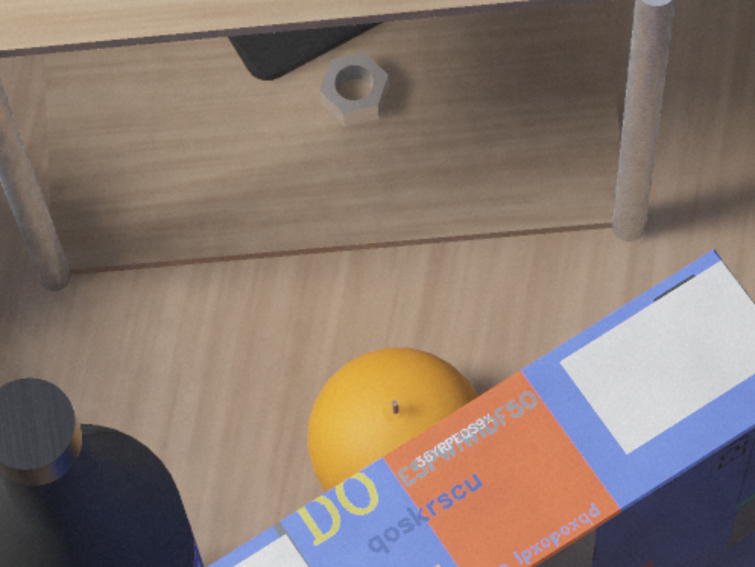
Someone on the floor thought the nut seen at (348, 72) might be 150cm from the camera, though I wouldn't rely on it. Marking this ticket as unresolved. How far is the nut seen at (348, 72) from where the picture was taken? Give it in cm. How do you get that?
True size ≈ 2.9 cm
Edge pixels: (321, 96), (388, 81)
Apparent size = √((388 - 321)² + (96 - 81)²) = 69 px
Focal length ≈ 2970 px
Depth = focal length × true size / apparent size = 2970 × 2.9 / 69 = 124.8 cm
